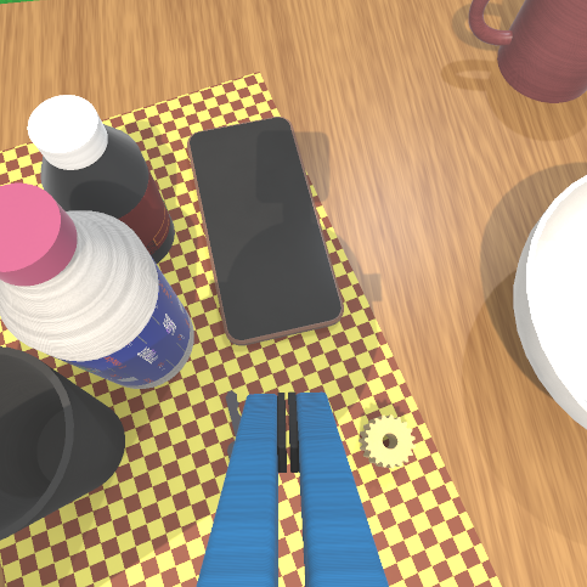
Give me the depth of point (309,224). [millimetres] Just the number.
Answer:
311
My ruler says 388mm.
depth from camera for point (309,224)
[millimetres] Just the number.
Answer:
388
